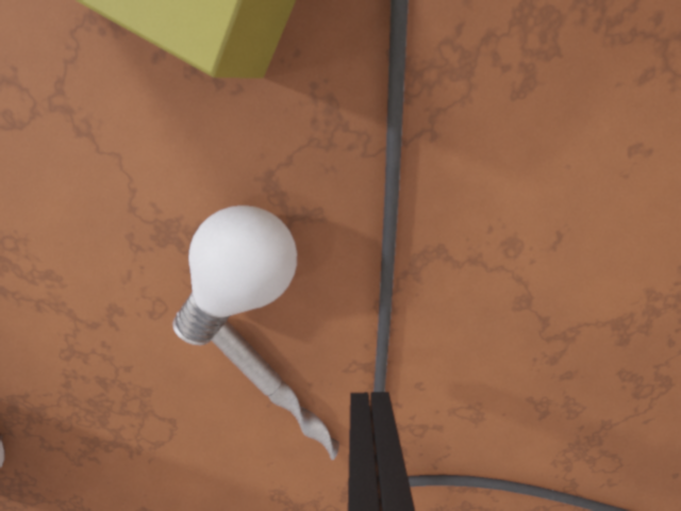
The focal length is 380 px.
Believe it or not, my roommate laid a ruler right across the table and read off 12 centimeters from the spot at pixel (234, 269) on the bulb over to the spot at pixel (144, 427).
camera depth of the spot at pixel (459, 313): 15.2 centimeters
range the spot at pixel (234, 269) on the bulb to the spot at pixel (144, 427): 12 centimeters
